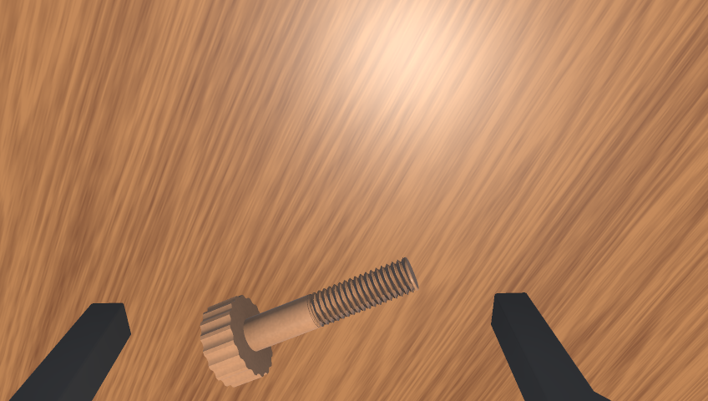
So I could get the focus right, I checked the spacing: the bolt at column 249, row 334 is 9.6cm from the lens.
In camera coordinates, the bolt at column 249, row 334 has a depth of 9.6cm.
